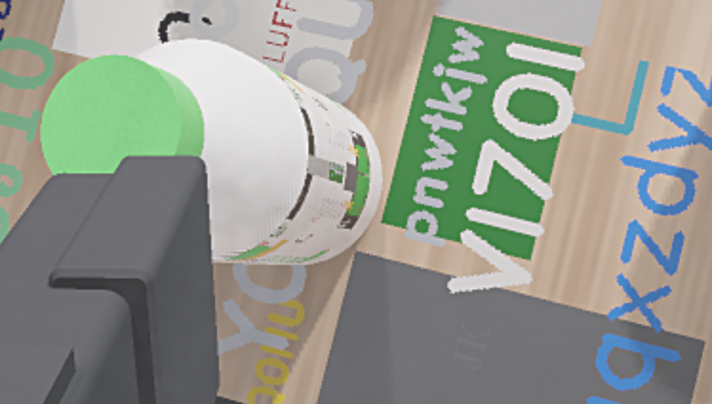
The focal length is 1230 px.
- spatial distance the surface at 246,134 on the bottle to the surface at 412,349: 11.5 centimetres
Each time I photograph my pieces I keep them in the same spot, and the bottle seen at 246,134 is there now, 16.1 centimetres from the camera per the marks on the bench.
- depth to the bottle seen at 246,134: 16.1 centimetres
